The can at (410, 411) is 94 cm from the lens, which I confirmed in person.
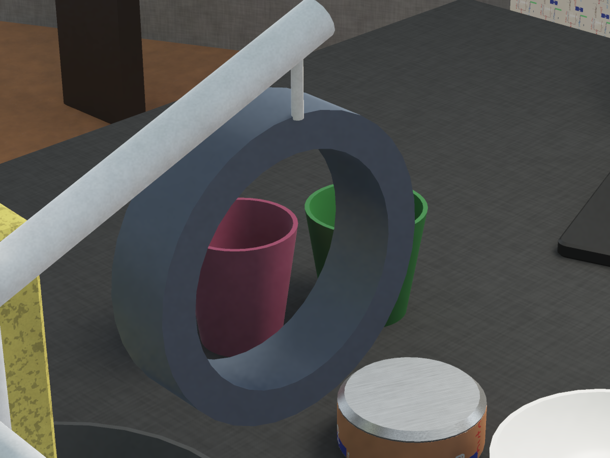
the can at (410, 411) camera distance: 94 cm
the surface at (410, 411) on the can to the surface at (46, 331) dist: 30.3 cm
